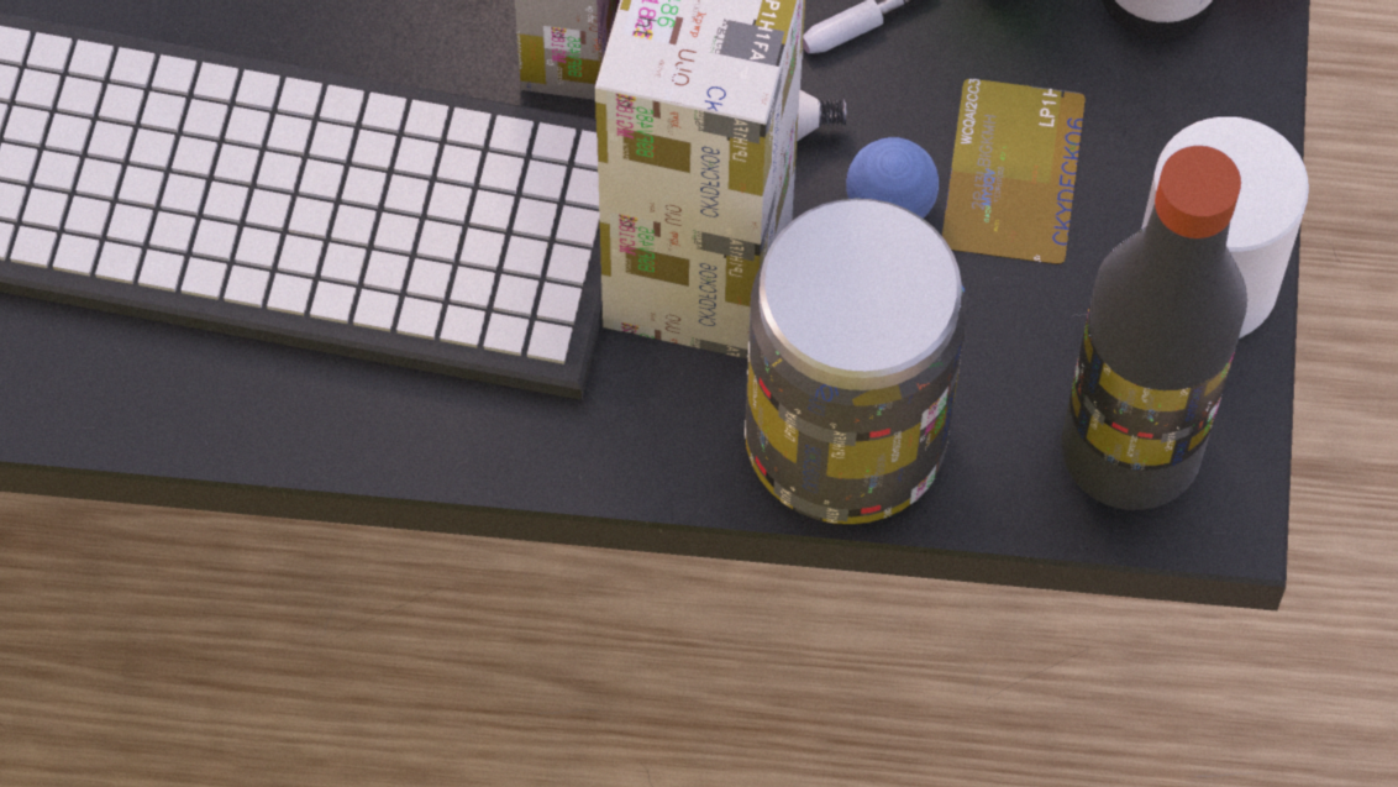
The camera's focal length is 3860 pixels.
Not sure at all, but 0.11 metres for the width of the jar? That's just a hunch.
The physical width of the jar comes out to 0.08 metres.
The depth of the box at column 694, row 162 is 1.51 metres.
